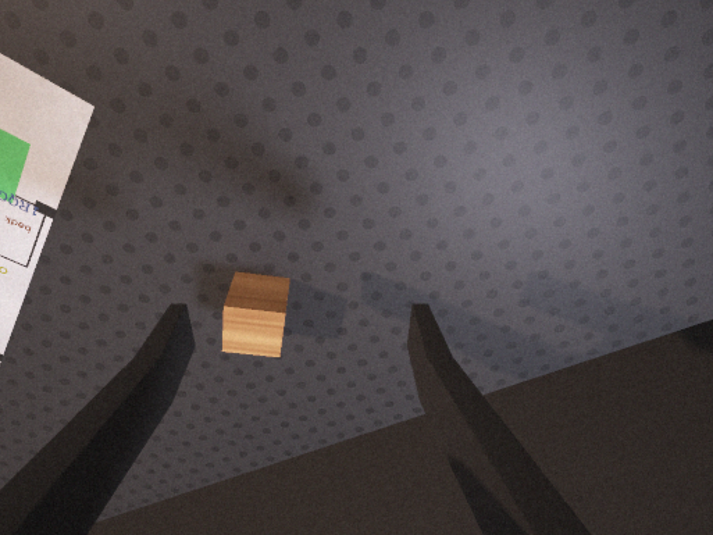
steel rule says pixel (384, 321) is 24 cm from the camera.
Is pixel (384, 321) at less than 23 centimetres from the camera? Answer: No
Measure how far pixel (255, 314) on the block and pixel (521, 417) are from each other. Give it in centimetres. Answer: I get 49.2 centimetres.
